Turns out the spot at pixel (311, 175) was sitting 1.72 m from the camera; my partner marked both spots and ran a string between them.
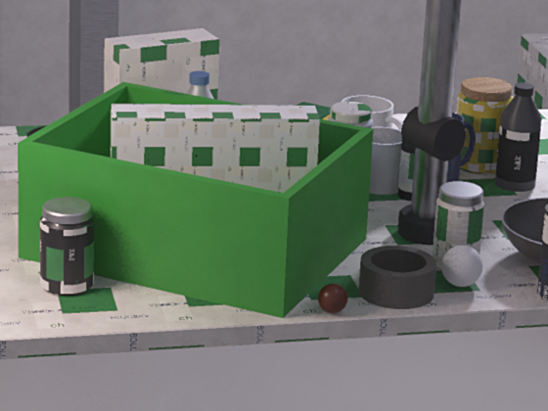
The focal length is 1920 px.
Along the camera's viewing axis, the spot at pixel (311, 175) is 1.72 m out.
